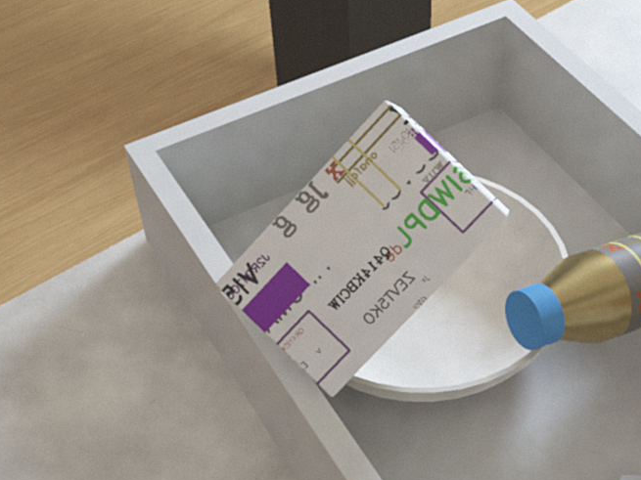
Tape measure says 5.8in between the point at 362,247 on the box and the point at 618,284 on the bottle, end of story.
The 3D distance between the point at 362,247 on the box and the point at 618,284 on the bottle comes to 5.8in.
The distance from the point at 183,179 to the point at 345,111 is 4.8in.
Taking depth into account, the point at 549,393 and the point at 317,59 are 58in apart.
